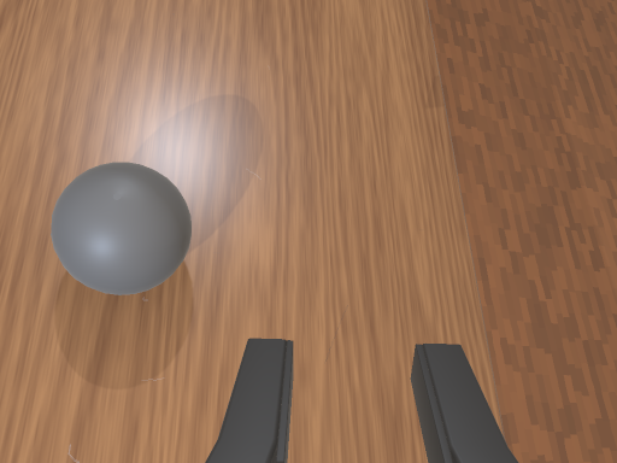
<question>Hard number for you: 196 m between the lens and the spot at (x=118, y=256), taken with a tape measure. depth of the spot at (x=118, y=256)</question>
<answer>About 196 millimetres, going by the photo. Is 196 m a typo?</answer>
